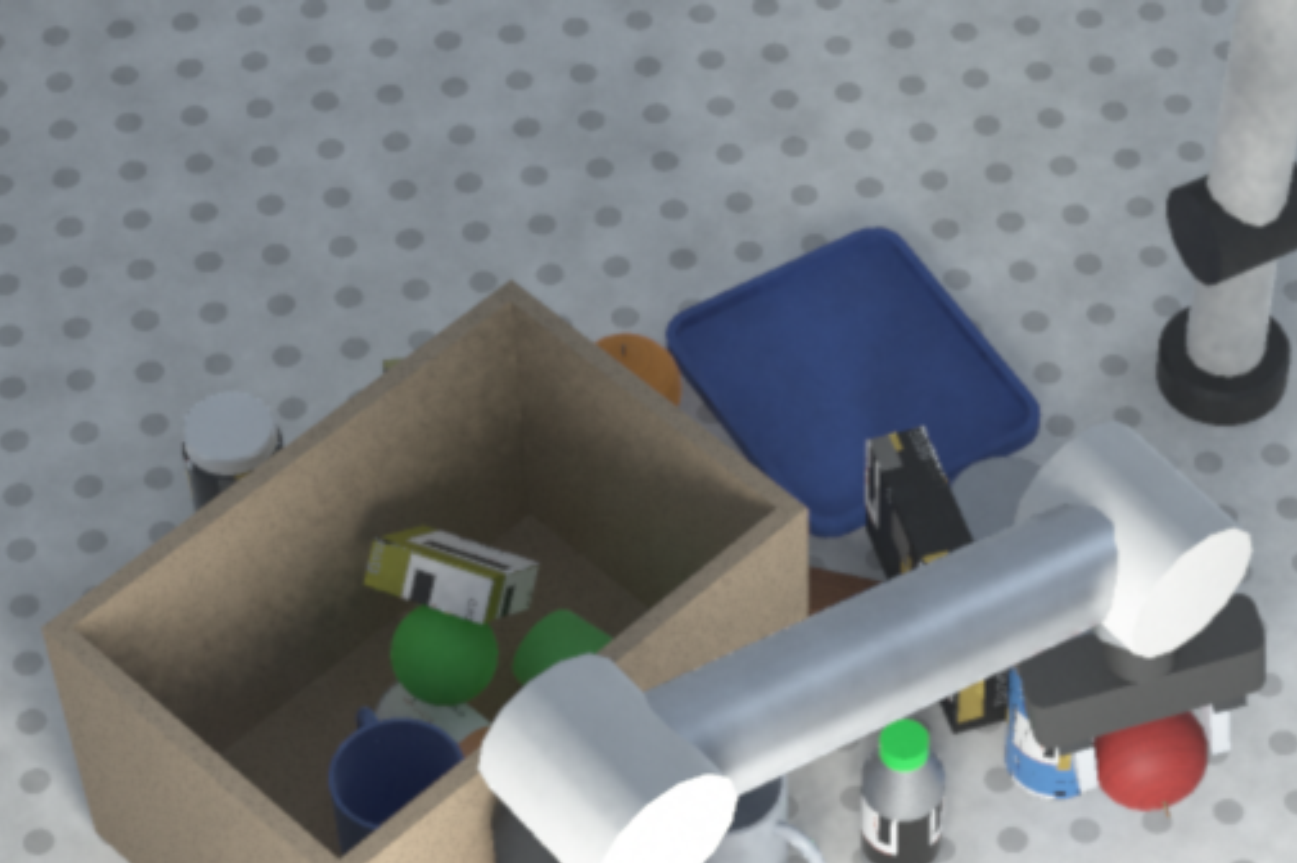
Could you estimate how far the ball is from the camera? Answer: 8.3 ft
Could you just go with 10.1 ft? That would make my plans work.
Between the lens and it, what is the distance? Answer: 8.3 ft
